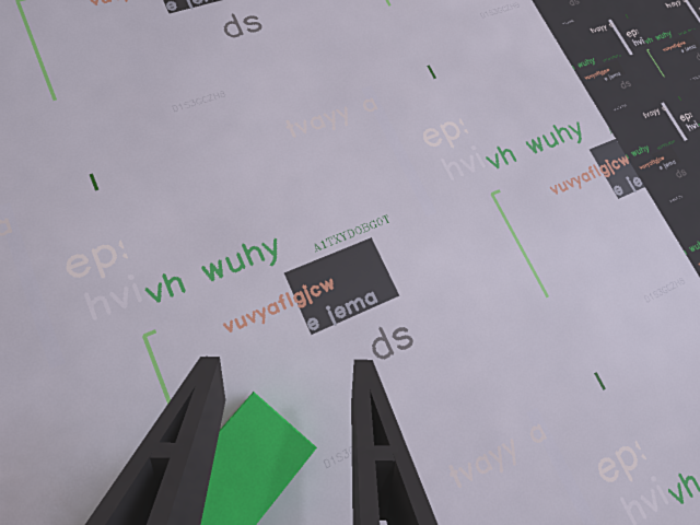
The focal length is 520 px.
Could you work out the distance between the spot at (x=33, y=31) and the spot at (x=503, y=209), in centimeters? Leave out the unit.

22.3

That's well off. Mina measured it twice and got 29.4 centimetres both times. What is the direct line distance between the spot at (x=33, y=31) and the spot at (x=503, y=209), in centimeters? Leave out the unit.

29.4

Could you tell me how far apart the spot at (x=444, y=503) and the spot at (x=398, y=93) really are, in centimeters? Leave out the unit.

23.8

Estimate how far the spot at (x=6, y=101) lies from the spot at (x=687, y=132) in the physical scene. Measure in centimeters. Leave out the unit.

177.4

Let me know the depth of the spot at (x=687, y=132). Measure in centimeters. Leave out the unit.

155.9

